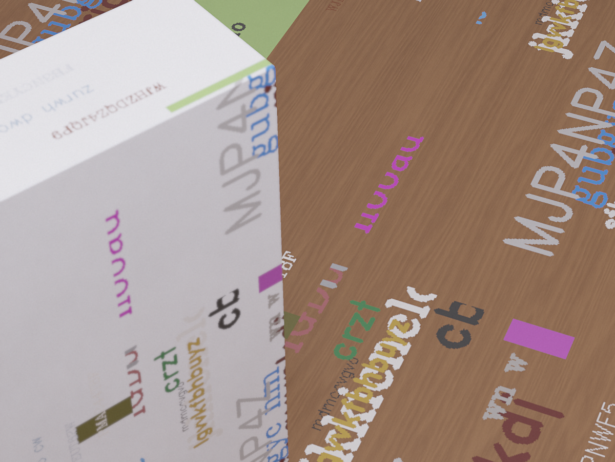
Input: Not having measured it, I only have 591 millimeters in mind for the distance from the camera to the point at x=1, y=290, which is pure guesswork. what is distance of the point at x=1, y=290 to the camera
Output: 450 millimeters
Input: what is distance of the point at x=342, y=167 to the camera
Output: 865 millimeters
